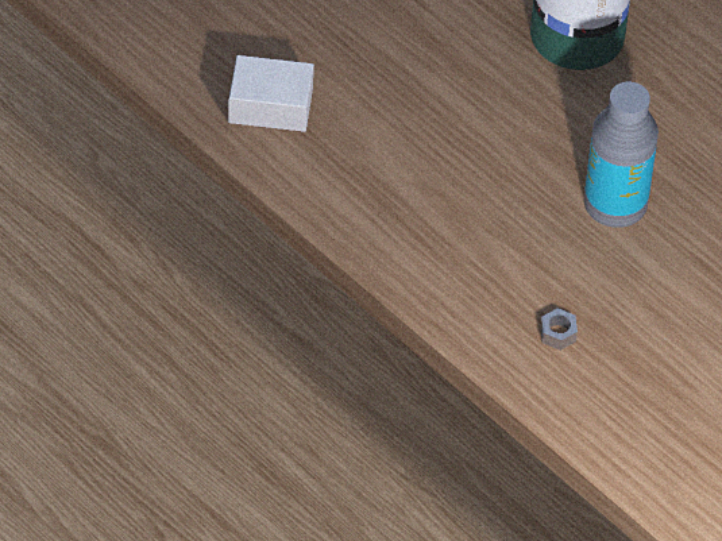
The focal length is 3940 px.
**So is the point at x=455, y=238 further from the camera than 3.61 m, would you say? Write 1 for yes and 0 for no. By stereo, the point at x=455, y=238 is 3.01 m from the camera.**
0

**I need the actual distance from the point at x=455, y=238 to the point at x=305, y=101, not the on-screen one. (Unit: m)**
I get 0.16 m.

